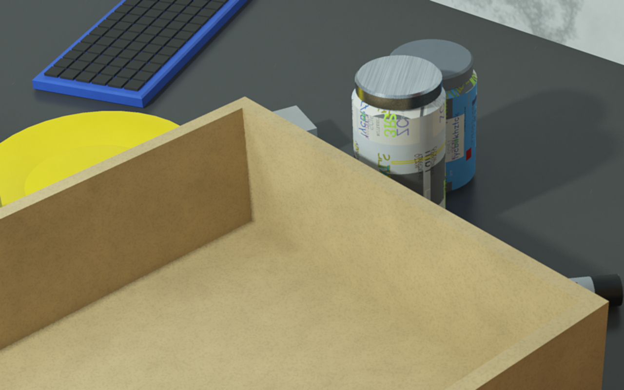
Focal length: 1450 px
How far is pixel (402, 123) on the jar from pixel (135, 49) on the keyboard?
Roughly 46.4 cm.
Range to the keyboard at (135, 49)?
Roughly 155.6 cm.
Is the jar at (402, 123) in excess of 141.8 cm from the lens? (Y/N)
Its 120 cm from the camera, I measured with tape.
N.
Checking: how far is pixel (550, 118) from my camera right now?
Roughly 144.8 cm.
